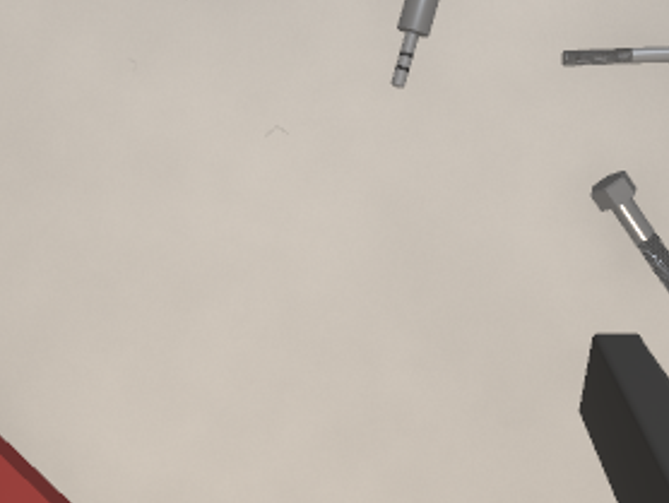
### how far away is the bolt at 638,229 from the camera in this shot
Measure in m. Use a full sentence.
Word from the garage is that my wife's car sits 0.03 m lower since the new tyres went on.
The scene depth at the bolt at 638,229 is 0.2 meters.

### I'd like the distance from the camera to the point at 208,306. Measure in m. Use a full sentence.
The point at 208,306 is at a depth of 0.204 meters.

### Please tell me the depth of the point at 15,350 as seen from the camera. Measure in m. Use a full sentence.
Measured from the camera, the point at 15,350 is 0.204 meters away.

